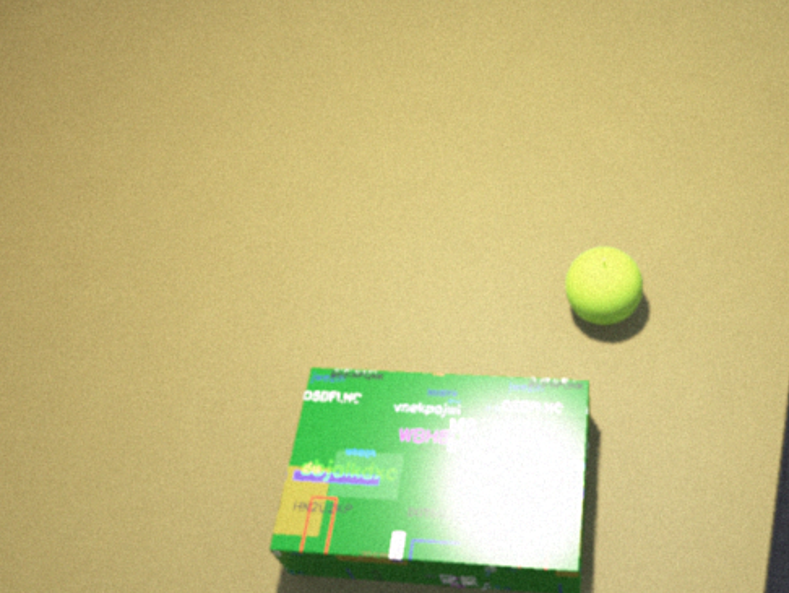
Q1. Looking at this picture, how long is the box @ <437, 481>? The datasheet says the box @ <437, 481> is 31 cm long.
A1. 31 cm

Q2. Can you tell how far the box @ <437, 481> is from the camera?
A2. 103.2 cm

